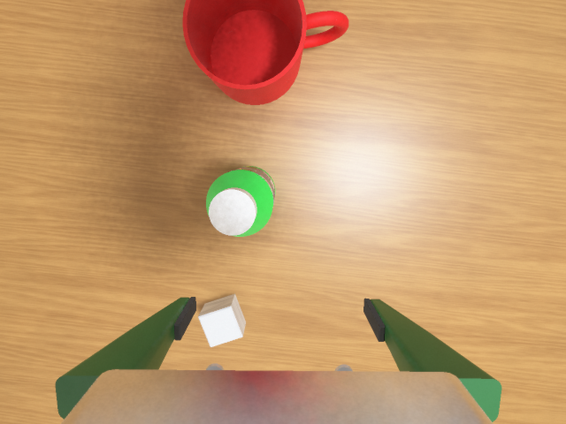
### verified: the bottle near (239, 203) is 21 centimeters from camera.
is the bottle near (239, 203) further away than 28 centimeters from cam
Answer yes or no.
No.

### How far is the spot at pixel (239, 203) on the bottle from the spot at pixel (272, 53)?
About 16 centimeters.

